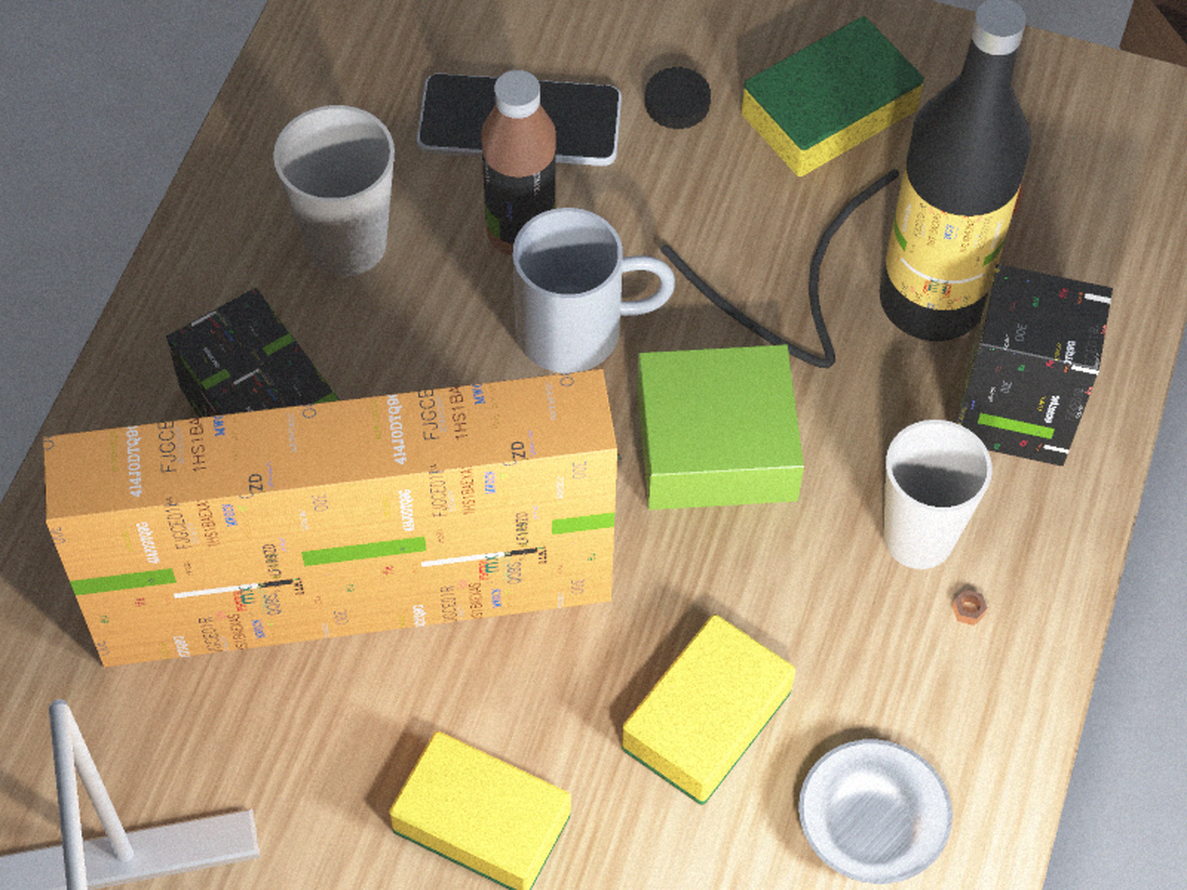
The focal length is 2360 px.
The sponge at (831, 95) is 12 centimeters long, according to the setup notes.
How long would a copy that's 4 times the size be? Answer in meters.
0.48
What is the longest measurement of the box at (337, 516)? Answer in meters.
0.33
